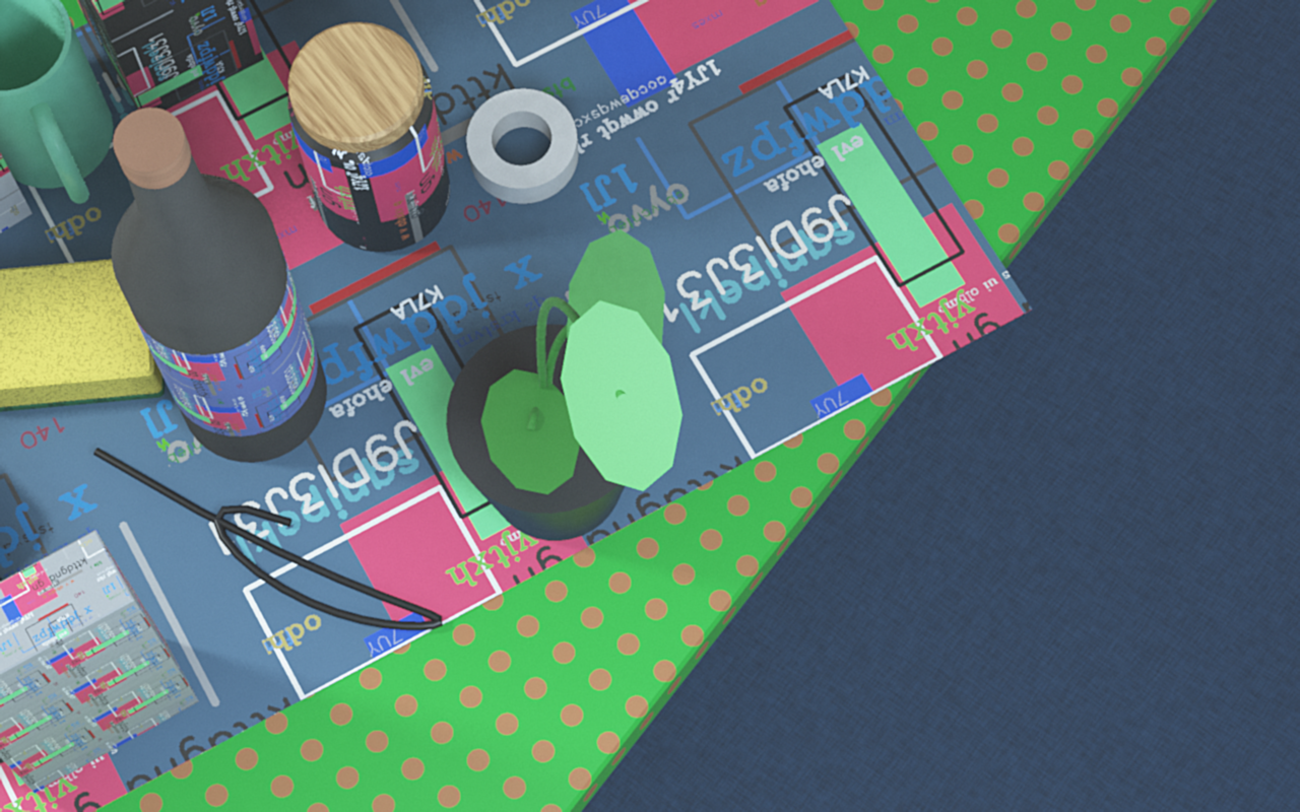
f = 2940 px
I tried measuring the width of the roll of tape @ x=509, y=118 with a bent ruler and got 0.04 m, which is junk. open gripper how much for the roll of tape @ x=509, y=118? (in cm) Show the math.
Depth ≈ 154.6 cm
Endpoints: (467, 146), (577, 146)
Size in the image = 577 − 467 = 110 px
Physical size = depth × size in the image / focal length = 154.6 × 110 / 2940 = 5.8 cm
